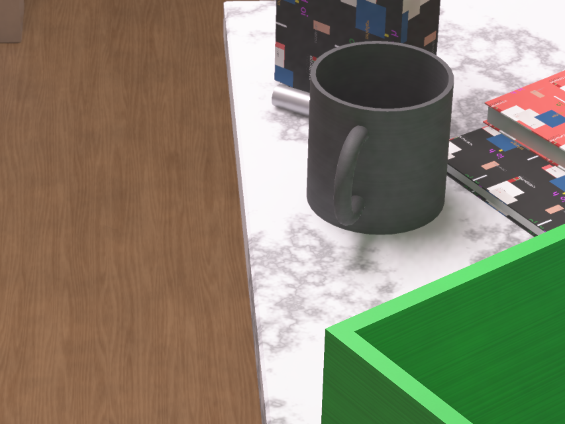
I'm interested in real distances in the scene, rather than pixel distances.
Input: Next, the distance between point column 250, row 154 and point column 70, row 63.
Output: 172.4cm
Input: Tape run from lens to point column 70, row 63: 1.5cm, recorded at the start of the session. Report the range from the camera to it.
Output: That 1.5cm doesn't fit this picture. I'd estimate 291.5cm.
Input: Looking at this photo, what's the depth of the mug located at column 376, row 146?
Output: 112.2cm
